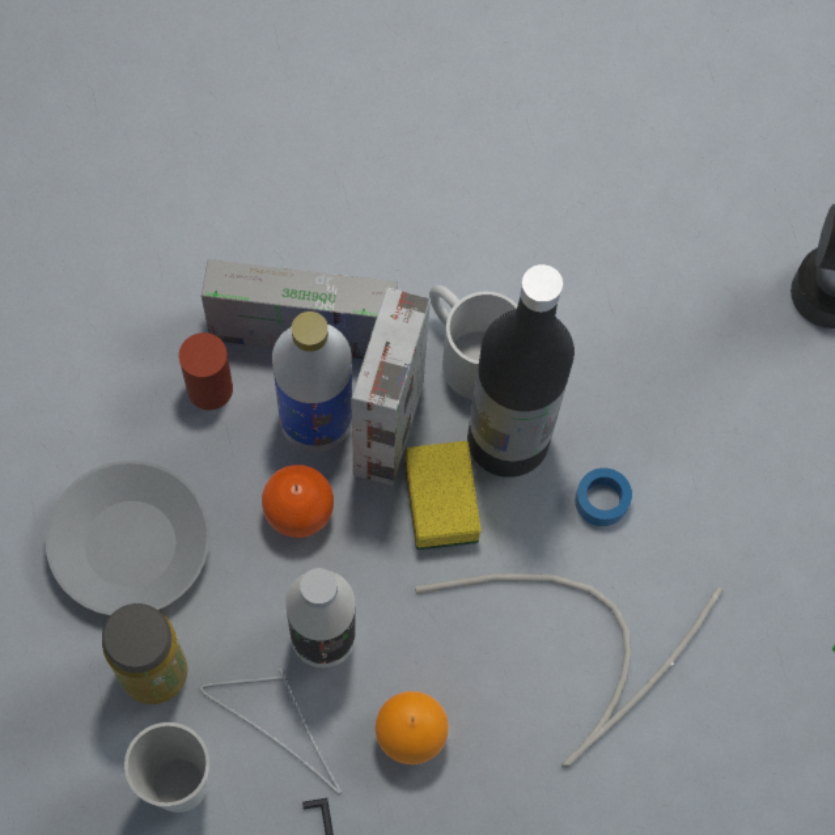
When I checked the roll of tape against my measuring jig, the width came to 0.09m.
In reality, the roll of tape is 0.09m wide.
